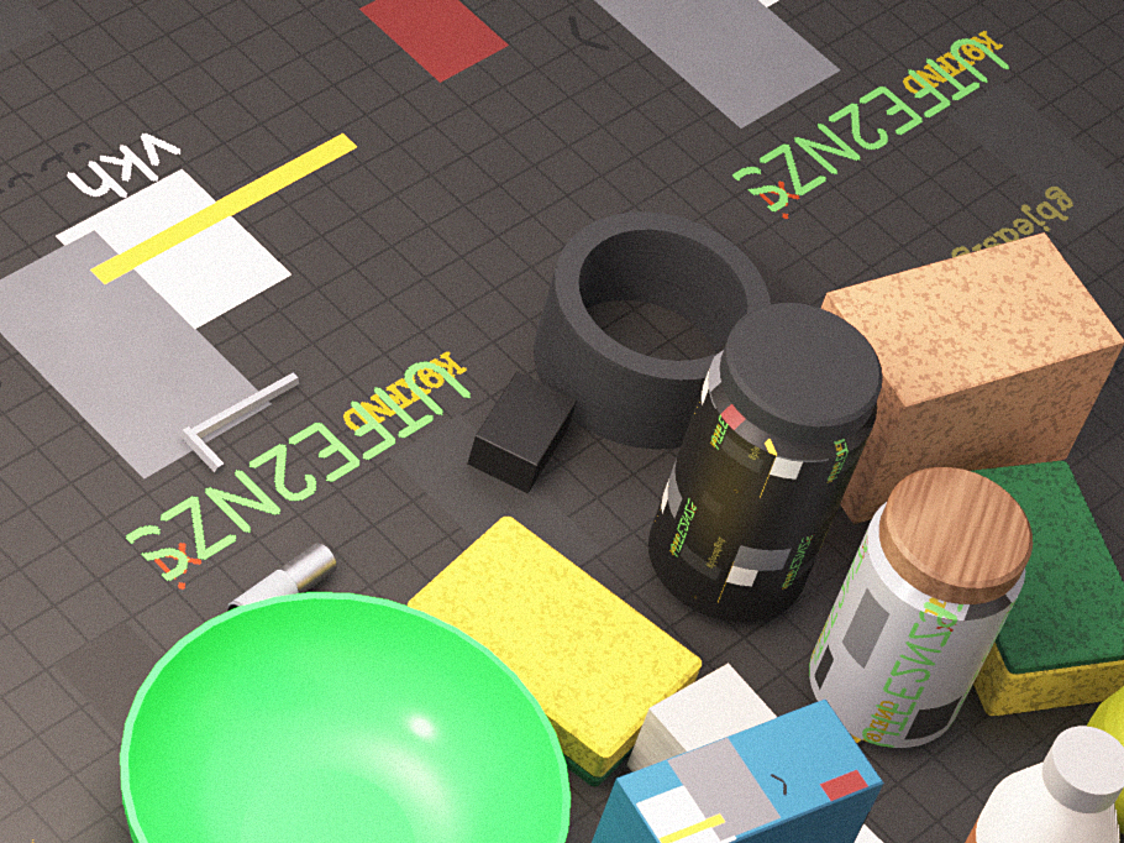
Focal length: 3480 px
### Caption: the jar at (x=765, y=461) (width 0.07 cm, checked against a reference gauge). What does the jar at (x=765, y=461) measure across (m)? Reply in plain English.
About 0.07 m, going by the photo. Is 0.07 cm a typo?

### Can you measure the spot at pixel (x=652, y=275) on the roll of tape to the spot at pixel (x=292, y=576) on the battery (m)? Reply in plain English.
That's roughly 0.25 m.

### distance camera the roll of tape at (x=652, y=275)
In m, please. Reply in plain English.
Around 1.57 m.

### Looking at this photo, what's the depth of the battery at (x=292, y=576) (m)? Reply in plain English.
About 1.43 m from the camera.

